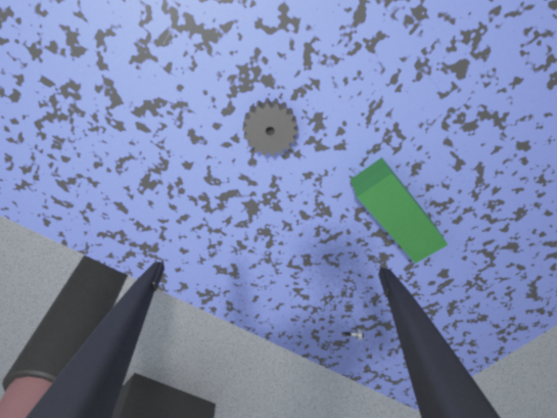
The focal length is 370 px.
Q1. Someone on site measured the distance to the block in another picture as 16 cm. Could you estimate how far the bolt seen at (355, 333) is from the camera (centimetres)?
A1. about 47.3 cm

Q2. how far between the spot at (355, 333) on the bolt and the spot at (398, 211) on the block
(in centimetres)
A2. about 20.1 cm

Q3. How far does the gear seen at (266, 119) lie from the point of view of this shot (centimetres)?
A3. about 31 cm

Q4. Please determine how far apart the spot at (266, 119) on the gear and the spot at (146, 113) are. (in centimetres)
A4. about 10.6 cm

